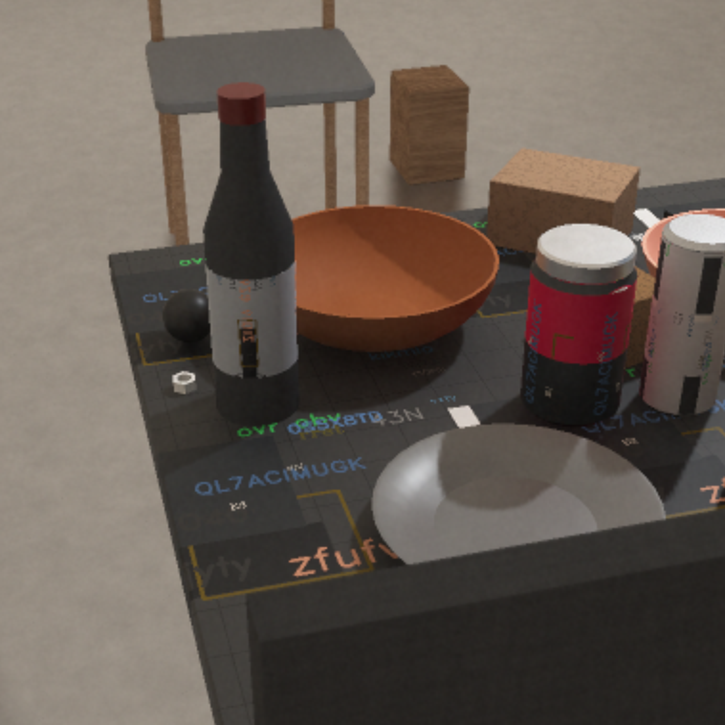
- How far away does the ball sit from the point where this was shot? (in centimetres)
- About 94.5 cm
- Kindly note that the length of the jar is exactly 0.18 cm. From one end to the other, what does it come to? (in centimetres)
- That 0.18 cm doesn't fit this picture. I'd estimate 13.7 cm.
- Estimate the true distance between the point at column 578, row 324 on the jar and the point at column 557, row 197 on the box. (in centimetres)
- About 26.9 cm
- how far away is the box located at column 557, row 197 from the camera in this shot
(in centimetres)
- About 105 cm
